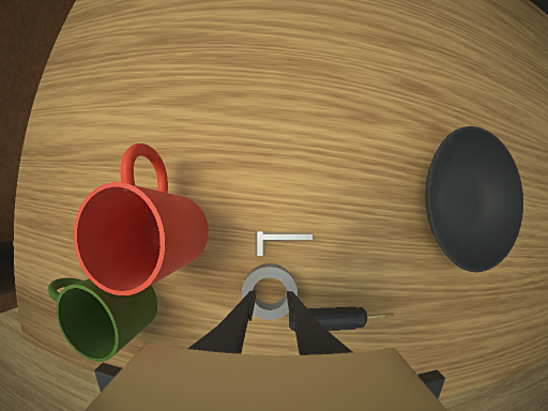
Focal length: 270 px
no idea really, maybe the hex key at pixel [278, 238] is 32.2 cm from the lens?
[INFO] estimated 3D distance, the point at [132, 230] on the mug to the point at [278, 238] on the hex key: 13.9 cm.
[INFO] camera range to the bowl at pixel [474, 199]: 25.9 cm.
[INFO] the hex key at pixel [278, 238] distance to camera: 25 cm.
